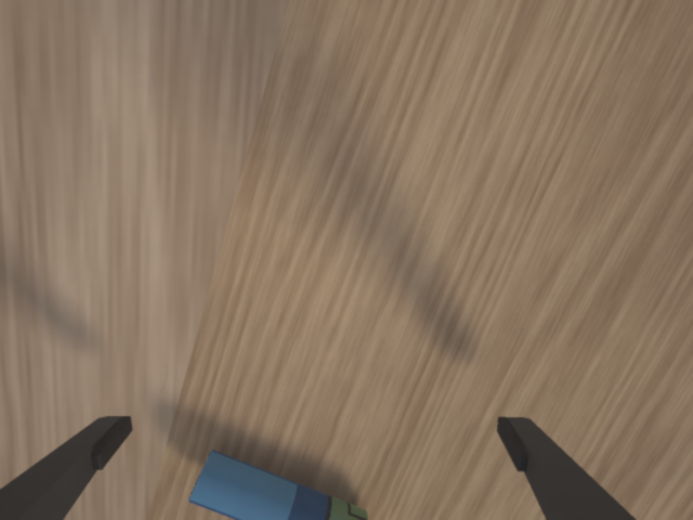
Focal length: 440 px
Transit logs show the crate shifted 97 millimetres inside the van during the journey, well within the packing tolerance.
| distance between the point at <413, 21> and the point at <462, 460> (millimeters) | 120 |
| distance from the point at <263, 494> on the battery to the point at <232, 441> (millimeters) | 18 |
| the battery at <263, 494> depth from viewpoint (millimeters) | 120 |
